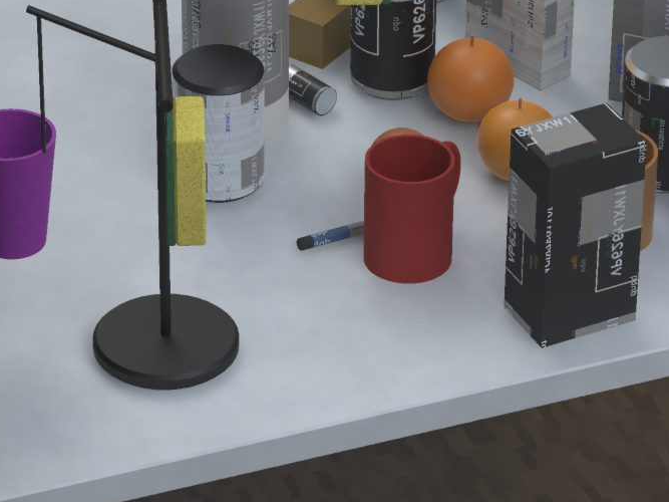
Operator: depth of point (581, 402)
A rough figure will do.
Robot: 435cm
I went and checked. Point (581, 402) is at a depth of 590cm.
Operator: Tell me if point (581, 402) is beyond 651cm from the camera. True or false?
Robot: False
